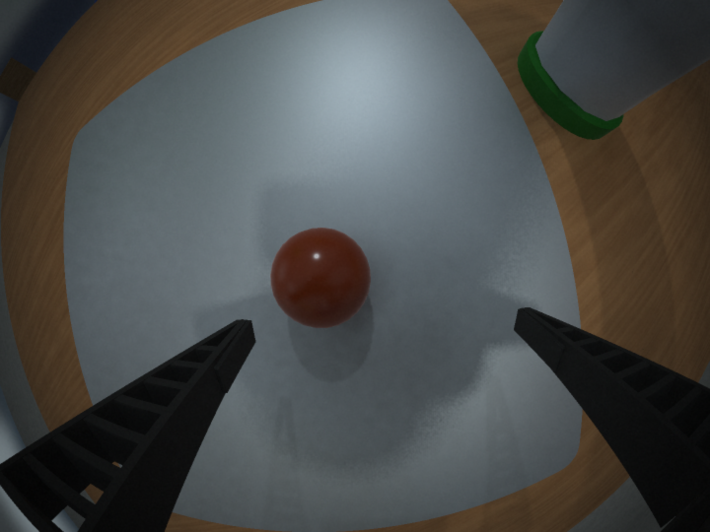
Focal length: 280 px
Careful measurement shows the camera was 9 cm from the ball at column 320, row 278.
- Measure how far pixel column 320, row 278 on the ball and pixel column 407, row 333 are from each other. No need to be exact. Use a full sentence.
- From pixel column 320, row 278 on the ball to pixel column 407, row 333 it is 6 cm.
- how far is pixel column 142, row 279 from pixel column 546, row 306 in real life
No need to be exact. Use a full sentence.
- A string stretched from pixel column 546, row 306 to pixel column 142, row 279 would measure 23 cm.
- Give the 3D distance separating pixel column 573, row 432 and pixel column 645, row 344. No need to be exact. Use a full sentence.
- A straight line from pixel column 573, row 432 to pixel column 645, row 344 would be 8 cm long.
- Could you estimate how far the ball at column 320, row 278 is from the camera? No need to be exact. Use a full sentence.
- The range from the camera to the ball at column 320, row 278 is 9 cm.
